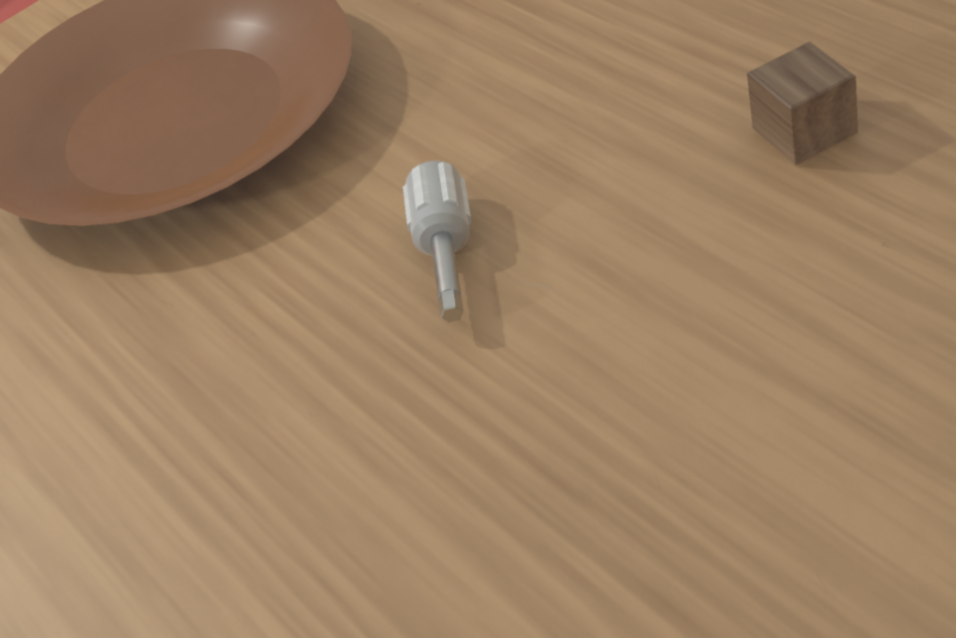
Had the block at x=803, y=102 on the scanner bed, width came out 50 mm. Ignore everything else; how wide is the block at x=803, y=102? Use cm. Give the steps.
Actual size ≈ 5.0 cm (as stated)
So the width is 5.0 cm.
